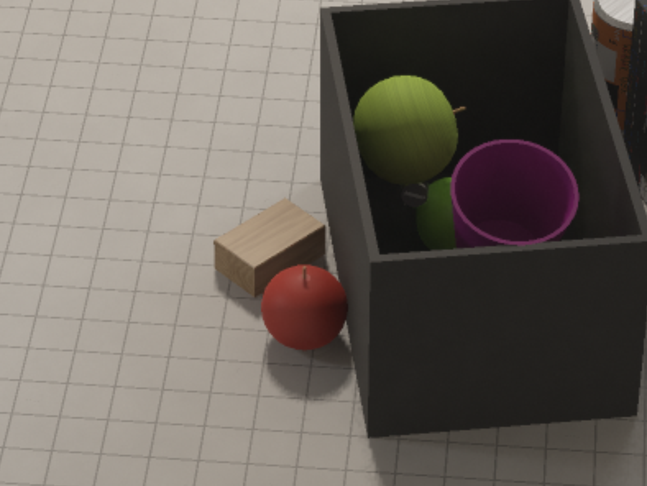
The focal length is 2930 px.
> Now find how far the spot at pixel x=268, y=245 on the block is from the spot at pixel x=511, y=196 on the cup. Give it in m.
0.22 m.
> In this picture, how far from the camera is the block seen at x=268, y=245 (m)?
2.25 m.
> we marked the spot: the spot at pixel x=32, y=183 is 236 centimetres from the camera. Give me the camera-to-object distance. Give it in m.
2.36 m.
